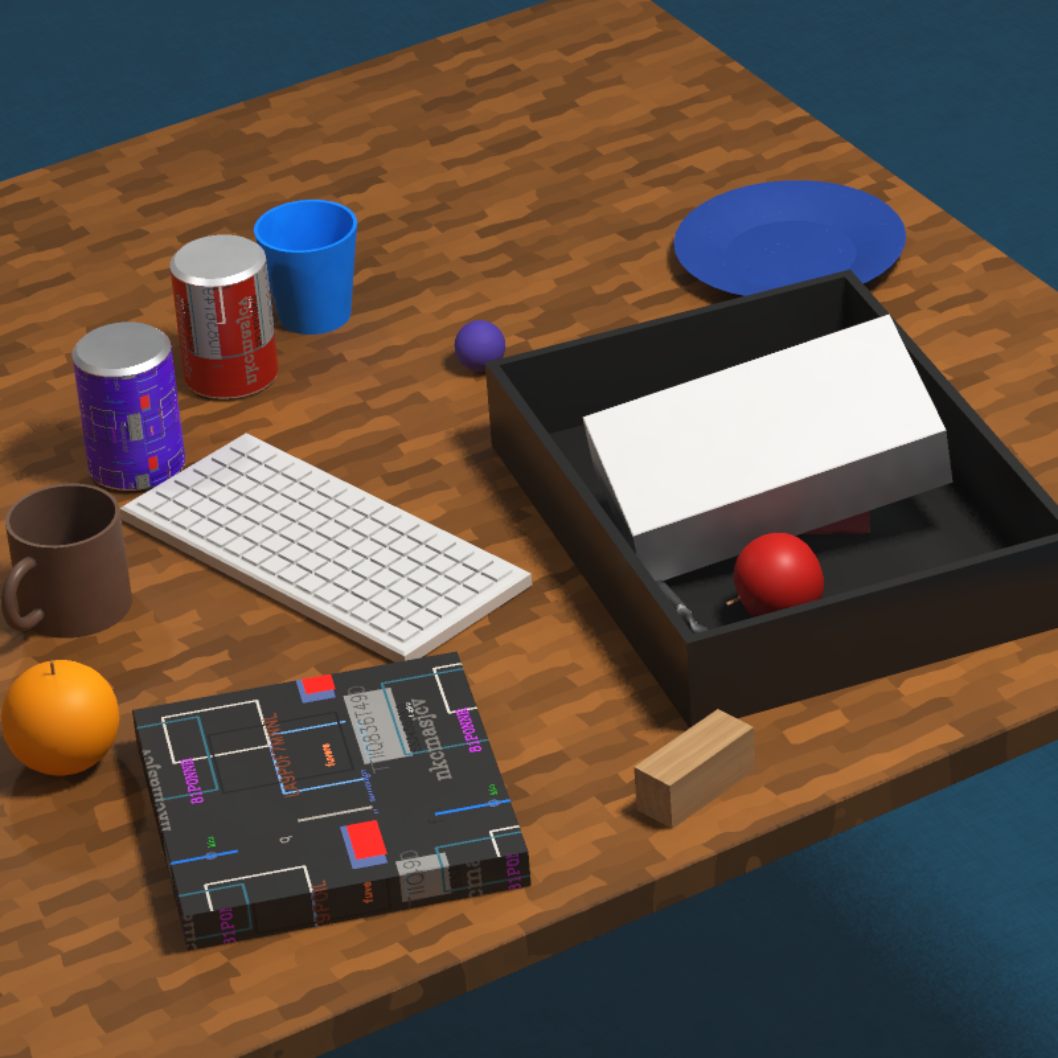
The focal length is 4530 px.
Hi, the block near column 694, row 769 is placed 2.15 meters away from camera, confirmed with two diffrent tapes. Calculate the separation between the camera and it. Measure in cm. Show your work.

Depth = 215.0 cm (your figure)
Answer: 215.0 cm
